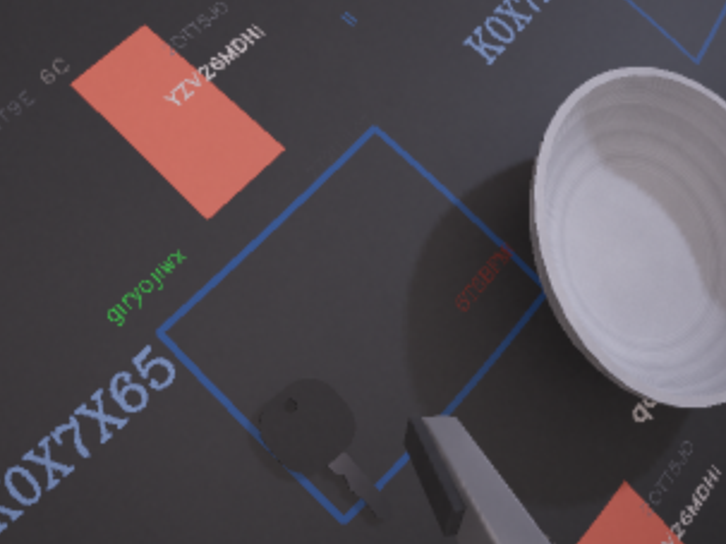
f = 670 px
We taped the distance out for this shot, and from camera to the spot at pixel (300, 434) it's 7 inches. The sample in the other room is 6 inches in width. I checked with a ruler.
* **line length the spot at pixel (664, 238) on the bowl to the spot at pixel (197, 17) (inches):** 7
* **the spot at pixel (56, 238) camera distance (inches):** 7
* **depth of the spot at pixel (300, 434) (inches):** 7
